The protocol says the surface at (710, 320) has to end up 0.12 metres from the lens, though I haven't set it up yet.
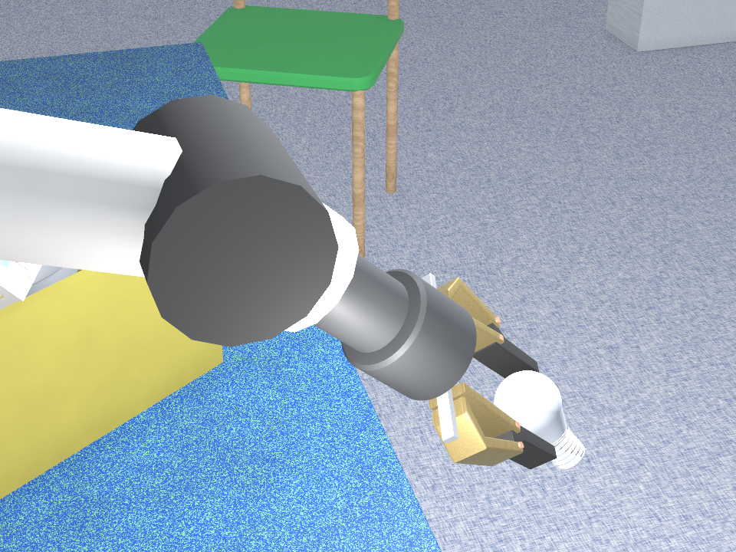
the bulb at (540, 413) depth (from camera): 0.75 metres.
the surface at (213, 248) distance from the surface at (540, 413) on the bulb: 0.32 metres.
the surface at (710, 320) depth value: 2.31 metres.
